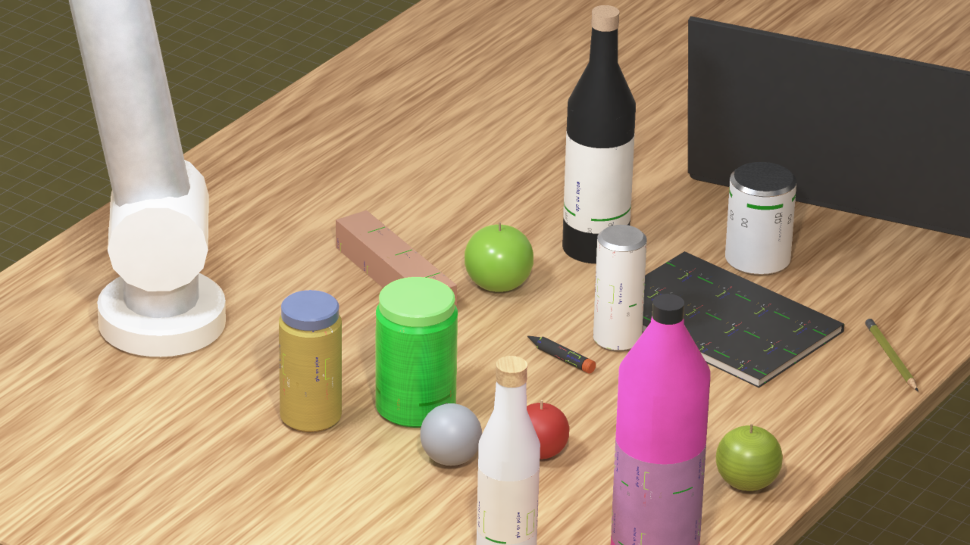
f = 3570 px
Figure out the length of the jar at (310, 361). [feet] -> About 0.5 feet
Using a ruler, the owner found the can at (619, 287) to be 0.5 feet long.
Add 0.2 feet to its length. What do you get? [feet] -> 0.7 feet
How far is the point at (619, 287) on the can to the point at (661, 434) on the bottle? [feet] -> About 1.6 feet
